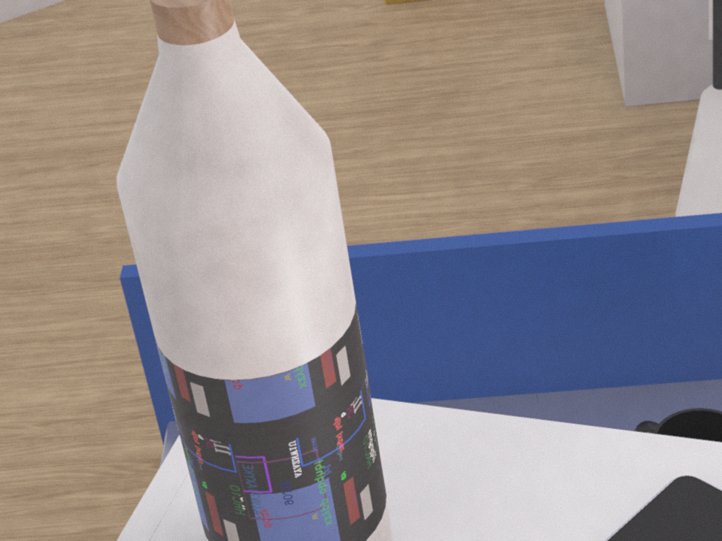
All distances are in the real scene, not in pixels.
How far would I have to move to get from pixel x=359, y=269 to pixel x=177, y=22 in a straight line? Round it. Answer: Approximately 36 inches.
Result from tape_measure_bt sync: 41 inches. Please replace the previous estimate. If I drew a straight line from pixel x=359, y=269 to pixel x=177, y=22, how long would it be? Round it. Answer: 41 inches.
